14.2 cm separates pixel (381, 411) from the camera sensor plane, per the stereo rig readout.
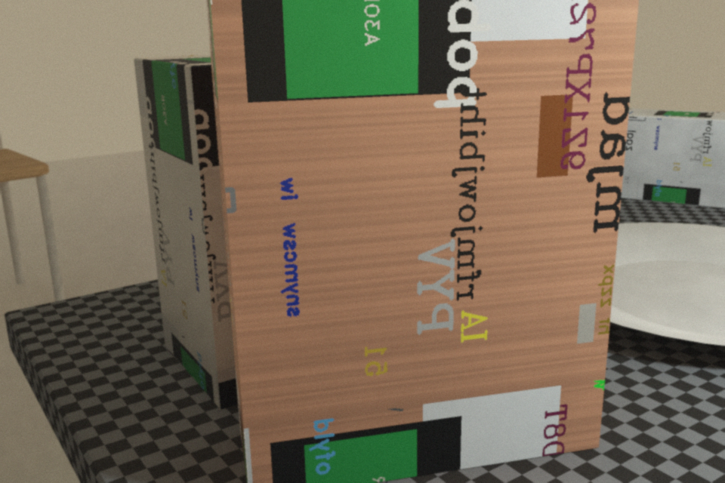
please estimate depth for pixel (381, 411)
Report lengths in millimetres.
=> 142 mm
